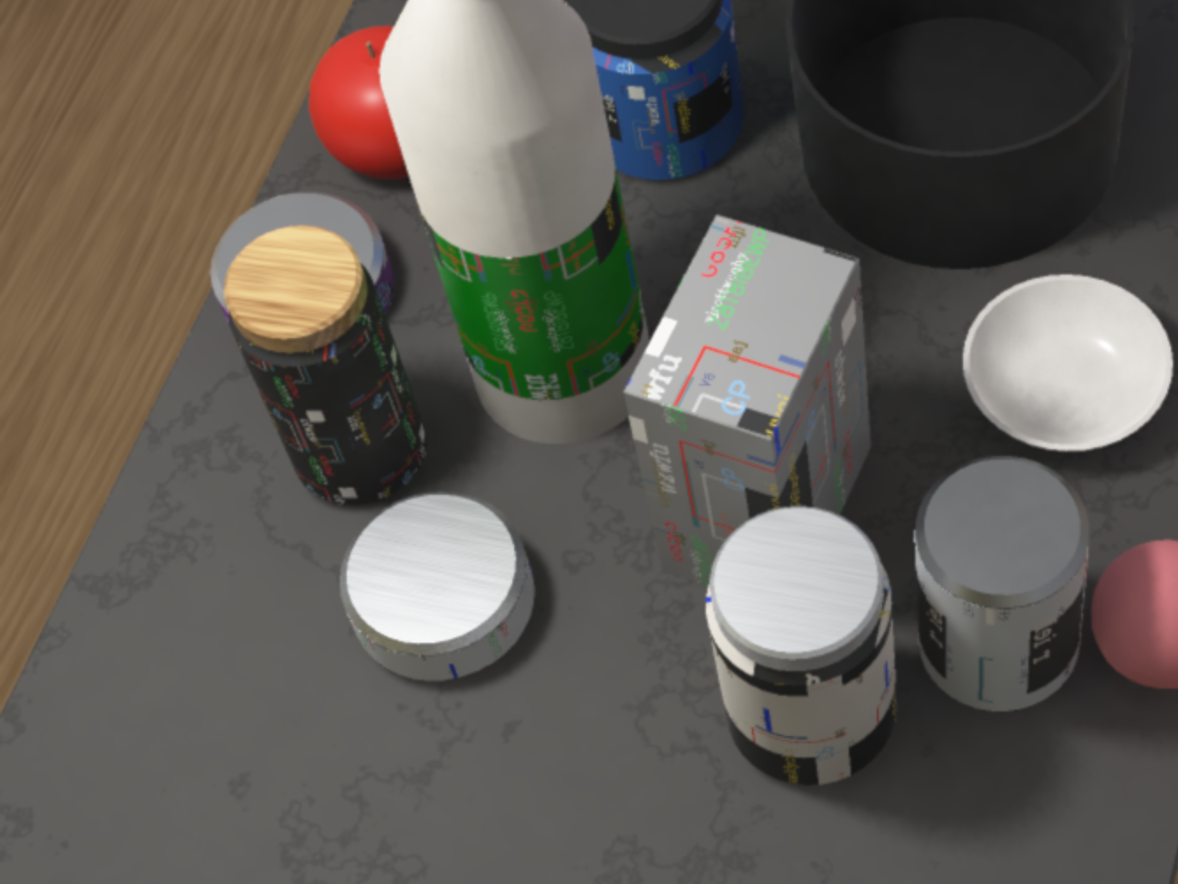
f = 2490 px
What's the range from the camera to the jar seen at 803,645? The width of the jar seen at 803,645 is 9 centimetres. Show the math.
Actual size = 9.0 cm (as stated)
Edges: (714, 652), (892, 639)
Size in the image = √((892 − 714)² + (652 − 639)²) = 178 px
Distance from the camera = focal length × actual size ÷ size in the image = 2490 × 9.0 ÷ 178 = 125.9 cm
